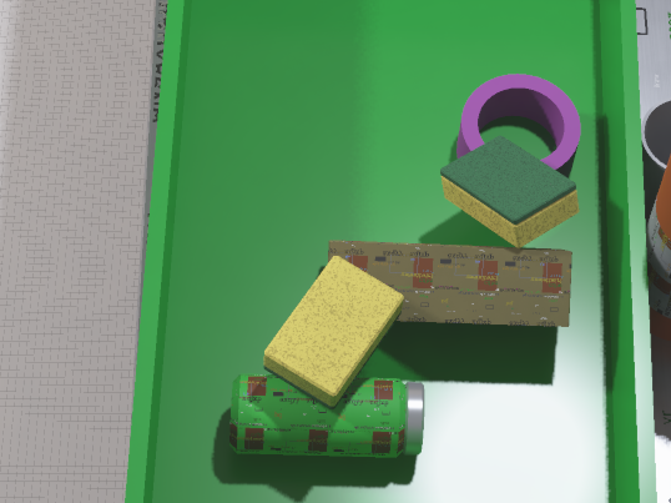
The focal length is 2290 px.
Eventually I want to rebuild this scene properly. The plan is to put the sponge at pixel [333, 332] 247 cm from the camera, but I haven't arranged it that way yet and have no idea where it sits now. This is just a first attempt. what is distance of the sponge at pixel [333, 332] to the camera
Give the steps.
Actual size ≈ 10.6 cm
Edge pixels: (294, 386), (371, 277)
Size in pixels = sqrt((371 - 294)^2 + (386 - 277)^2) = 133 px
Depth = focal length * actual size / size in pixels = 2290 * 10.6 / 133 = 182.5 cm
